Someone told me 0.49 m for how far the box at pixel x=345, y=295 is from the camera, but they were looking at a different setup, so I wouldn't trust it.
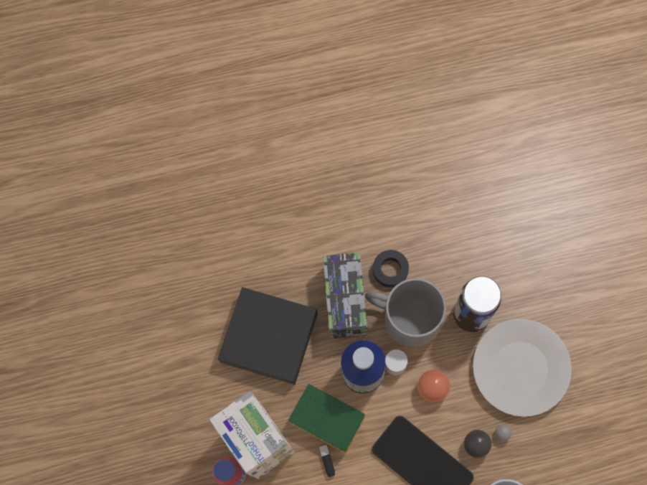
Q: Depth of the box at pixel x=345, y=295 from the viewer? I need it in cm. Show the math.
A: Physical size ≈ 12.9 cm
Edges: (341, 254), (348, 336)
Size in pixels = √((348 - 341)² + (336 - 254)²) = 82 px
Focal length ≈ 960 px
Depth = focal length · physical size / size in pixels = 960 · 12.9 / 82 = 151.0 cm
